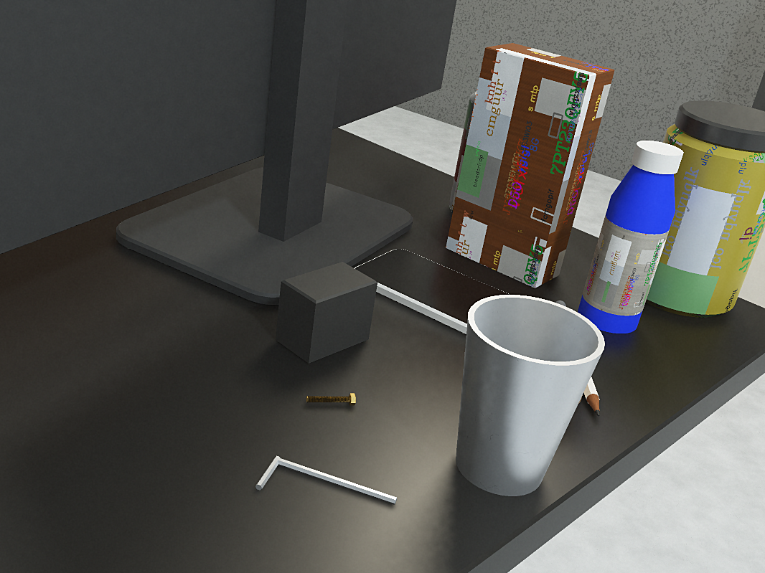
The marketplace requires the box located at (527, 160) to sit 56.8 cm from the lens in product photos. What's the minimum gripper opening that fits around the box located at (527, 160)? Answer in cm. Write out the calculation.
Distance ≈ 65.1 cm
Endpoints: (465, 150), (584, 181)
Size in the image = √((584 - 465)² + (181 - 150)²) = 123 px
Focal length ≈ 840 px
Real size = distance · size in the image / focal length = 65.1 · 123 / 840 = 9.5 cm
